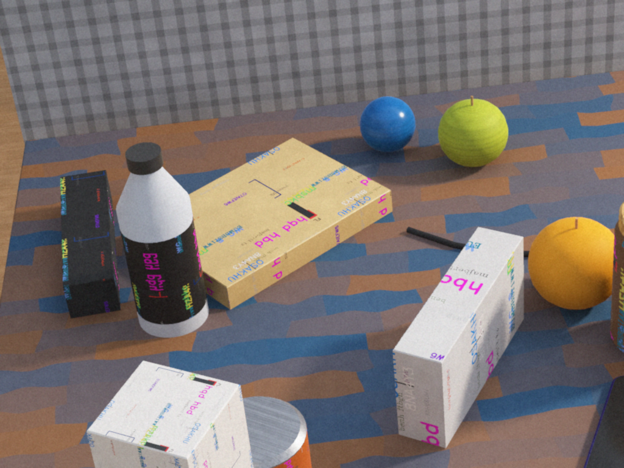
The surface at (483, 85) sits 1.606 m from the camera.
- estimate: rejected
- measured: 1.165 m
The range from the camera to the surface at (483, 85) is 1.165 m.
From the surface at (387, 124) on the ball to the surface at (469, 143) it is 0.064 m.
